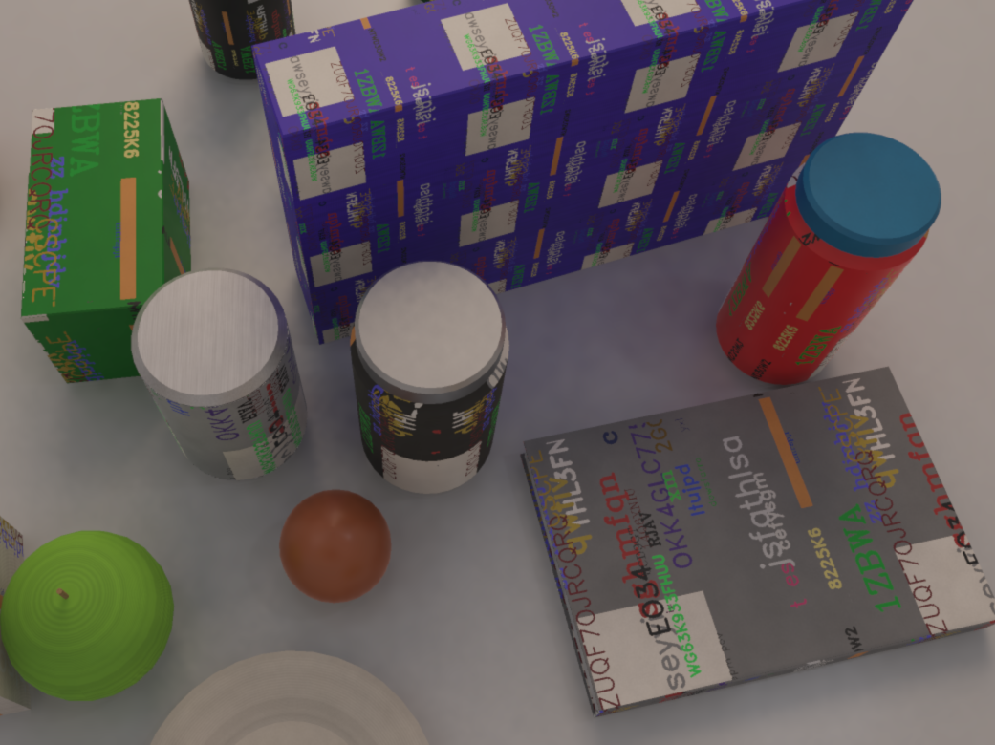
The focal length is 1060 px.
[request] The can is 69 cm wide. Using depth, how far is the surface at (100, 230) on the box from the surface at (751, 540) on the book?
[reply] 375 millimeters
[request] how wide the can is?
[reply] That 69 cm doesn't fit this picture. I'd estimate 69 millimeters.
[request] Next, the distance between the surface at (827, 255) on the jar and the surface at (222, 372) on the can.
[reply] 283 millimeters
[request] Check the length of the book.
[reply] 212 millimeters
